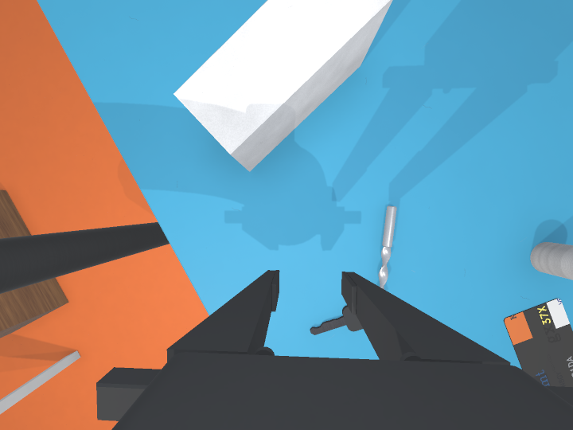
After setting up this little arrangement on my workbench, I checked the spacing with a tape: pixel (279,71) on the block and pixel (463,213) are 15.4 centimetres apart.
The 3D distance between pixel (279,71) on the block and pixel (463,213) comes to 15.4 centimetres.
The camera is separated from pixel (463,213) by 14.8 centimetres.
